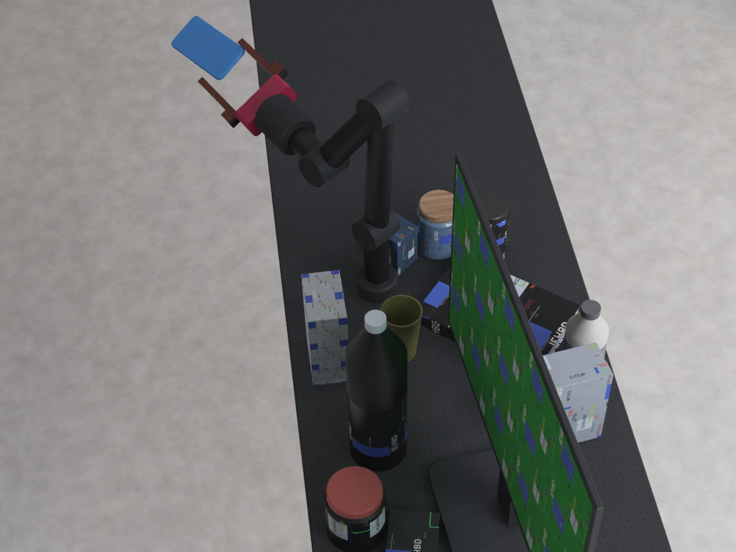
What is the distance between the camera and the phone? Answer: 2.15 meters
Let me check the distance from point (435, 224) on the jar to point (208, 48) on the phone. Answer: 0.48 meters
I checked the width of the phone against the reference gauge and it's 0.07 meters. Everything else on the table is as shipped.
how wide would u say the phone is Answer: 0.07 meters
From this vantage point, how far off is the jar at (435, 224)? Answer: 2.2 meters
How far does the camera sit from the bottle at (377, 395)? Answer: 1.83 meters
